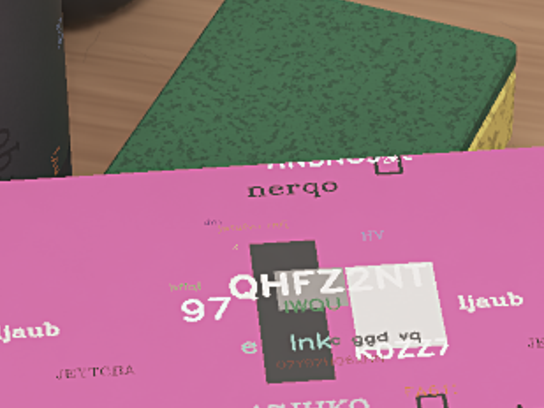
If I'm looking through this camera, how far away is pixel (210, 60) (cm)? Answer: About 62.7 centimetres from the camera.
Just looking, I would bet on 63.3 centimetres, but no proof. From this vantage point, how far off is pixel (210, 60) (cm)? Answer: It's about 62.7 centimetres away.
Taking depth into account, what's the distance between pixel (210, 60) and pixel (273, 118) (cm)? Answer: Close to 2.3 centimetres.
